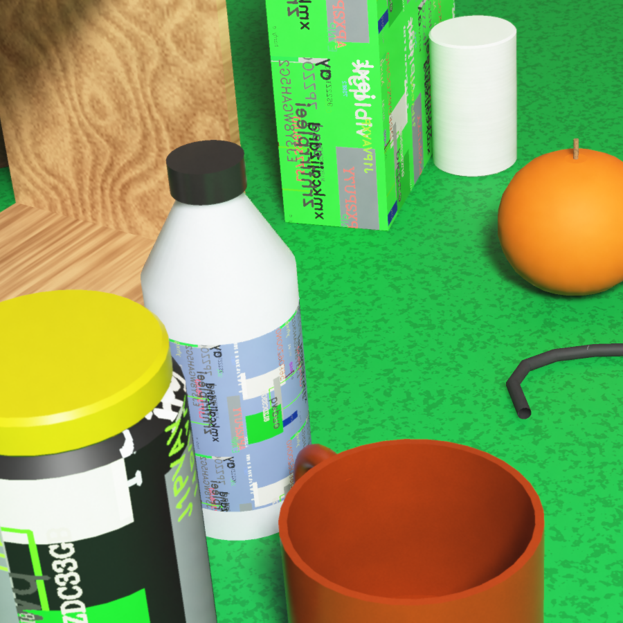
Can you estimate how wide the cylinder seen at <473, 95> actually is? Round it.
0.05 m
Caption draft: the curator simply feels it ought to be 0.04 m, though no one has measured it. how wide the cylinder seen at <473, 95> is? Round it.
0.05 m
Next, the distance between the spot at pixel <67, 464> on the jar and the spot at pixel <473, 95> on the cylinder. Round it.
0.47 m
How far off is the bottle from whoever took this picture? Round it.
0.6 m
